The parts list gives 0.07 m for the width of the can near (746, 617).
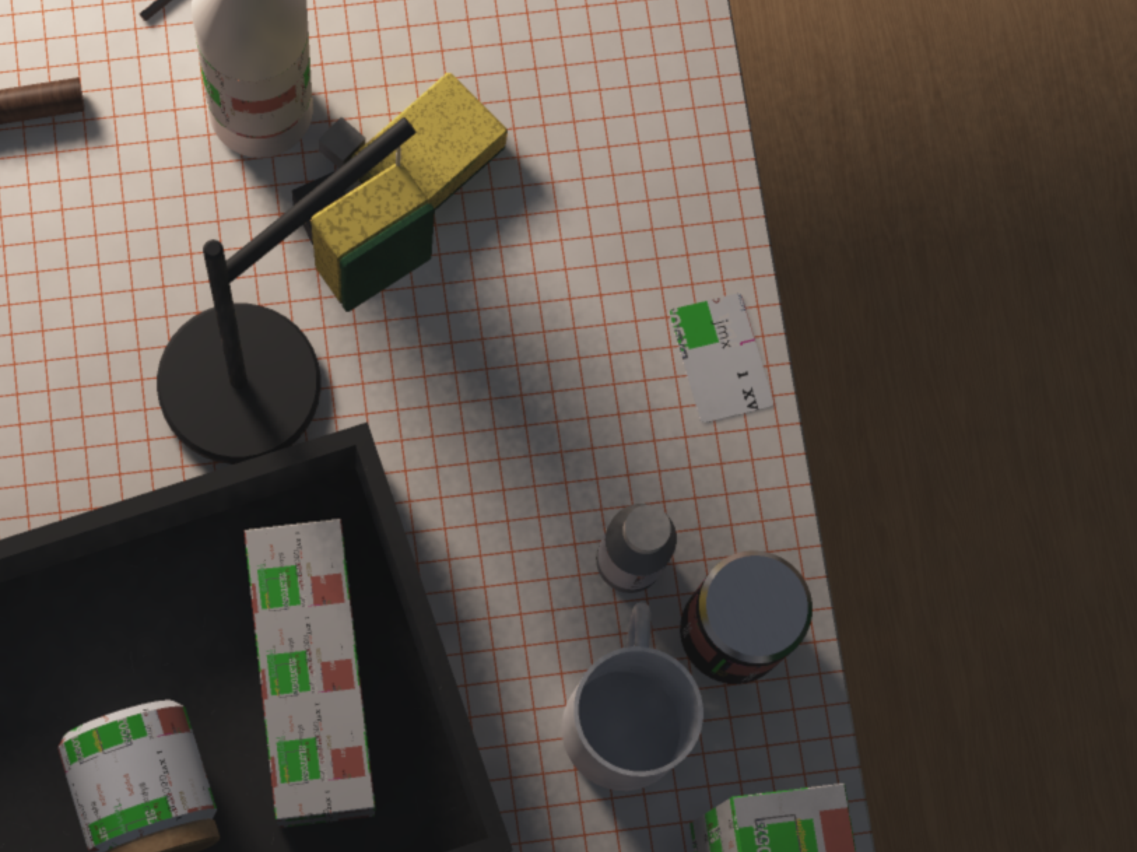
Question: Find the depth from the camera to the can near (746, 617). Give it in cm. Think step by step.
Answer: Physical size = 7.0 cm (as stated)
Edges: (706, 578), (784, 656)
Size in pixels = sqrt((784 - 706)**2 + (656 - 578)**2) = 110 px
Focal length ~ 2480 px
Depth = focal length * physical size / size in pixels = 2480 * 7.0 / 110 = 157.8 cm
